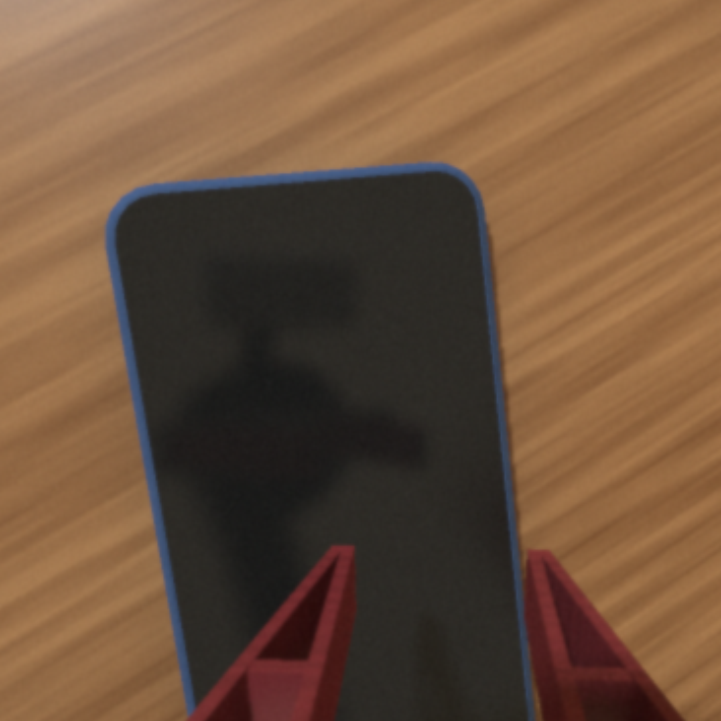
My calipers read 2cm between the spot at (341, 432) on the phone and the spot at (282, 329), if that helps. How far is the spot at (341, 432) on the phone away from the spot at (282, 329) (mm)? Based on your figure, 20 mm.
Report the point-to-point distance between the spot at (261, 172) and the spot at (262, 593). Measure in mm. I get 72 mm.
